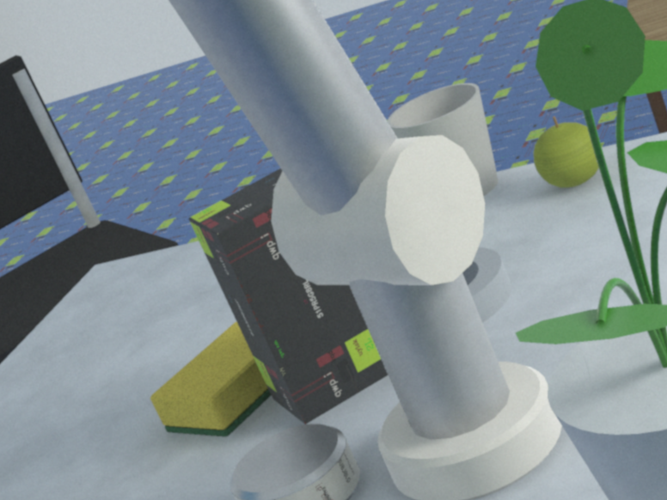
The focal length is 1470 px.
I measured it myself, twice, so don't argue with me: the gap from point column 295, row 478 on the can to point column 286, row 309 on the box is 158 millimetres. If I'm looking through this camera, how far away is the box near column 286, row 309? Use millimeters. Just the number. 1079
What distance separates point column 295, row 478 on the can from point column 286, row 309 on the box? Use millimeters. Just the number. 158
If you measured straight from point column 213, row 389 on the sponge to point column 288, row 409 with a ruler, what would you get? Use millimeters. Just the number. 60
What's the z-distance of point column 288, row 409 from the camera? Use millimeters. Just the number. 1130
